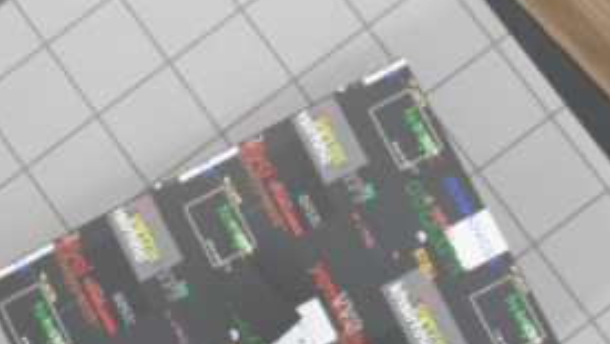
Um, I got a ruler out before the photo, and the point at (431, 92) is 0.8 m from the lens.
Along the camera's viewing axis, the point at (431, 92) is 0.8 m out.
